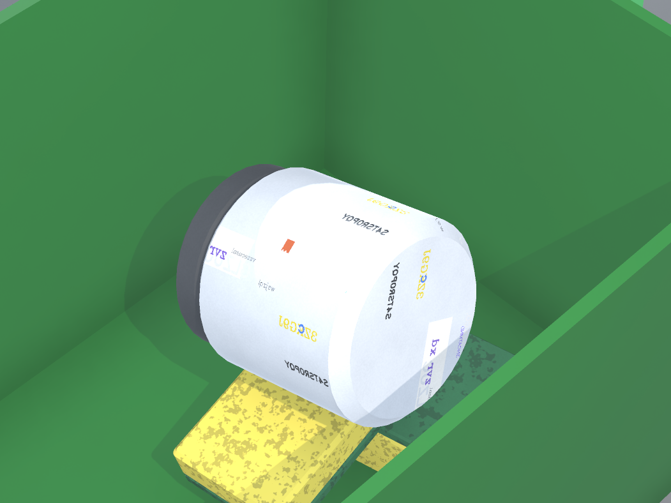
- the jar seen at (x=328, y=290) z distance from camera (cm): 70.3
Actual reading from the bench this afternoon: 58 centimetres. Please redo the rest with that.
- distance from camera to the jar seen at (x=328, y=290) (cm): 58
